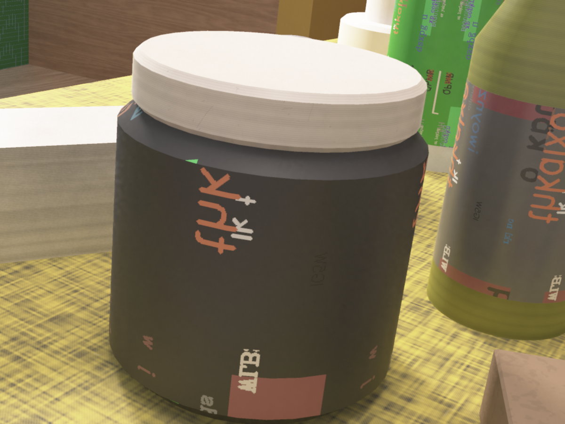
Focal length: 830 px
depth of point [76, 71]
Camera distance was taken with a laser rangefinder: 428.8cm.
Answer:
428.8cm.
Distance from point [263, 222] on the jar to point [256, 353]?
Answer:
About 3.7cm.
